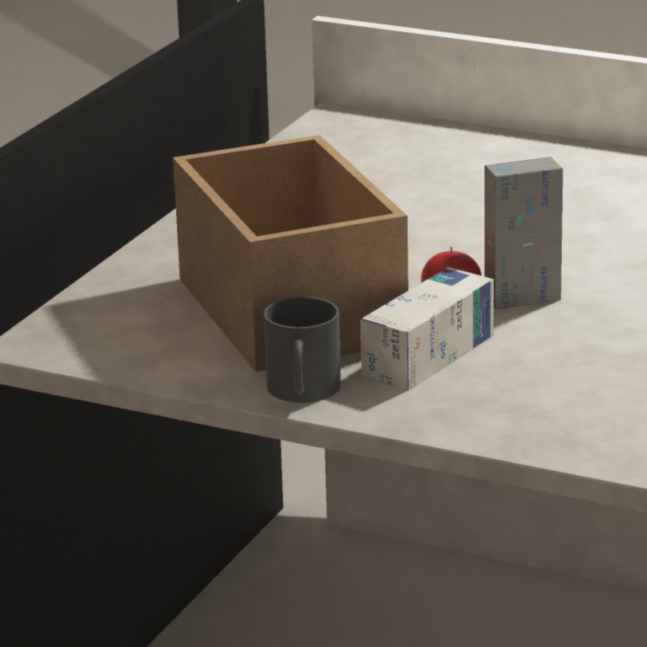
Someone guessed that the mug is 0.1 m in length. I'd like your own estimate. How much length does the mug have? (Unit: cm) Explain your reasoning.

Depth: about 290.2 cm
Endpoints: (301, 296), (303, 402)
Size in the image = sqrt((303 - 301)^2 + (402 - 296)^2) = 106 px
Focal length: about 2460 px
Actual size = depth * size in the image / focal length = 290.2 * 106 / 2460 = 12.5 cm
